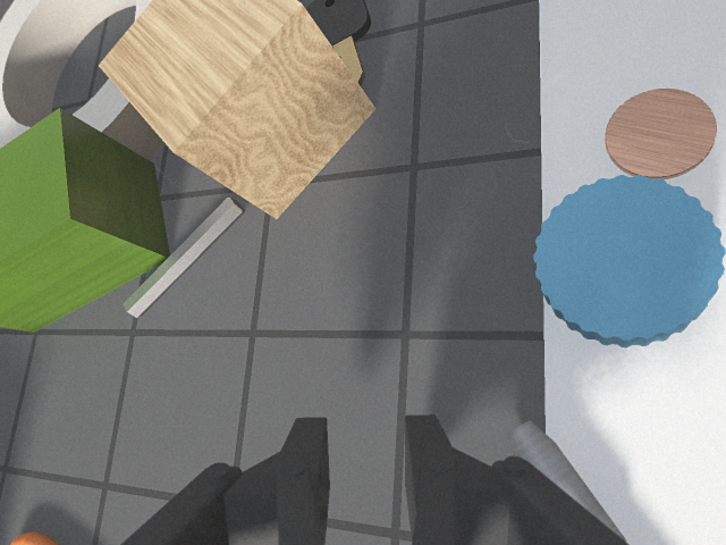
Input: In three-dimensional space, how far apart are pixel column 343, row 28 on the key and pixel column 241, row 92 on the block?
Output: Around 6.7 cm, point to point.
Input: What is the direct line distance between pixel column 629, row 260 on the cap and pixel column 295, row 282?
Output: 9.8 cm
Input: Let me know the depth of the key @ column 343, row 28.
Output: It's roughly 19.2 cm from the lens.
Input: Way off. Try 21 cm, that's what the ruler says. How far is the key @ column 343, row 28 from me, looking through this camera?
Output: It's 21 cm away.
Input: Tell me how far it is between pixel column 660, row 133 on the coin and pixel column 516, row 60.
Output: I get 5.3 cm.
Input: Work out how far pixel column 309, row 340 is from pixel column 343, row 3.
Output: Straight line: 13.3 cm.
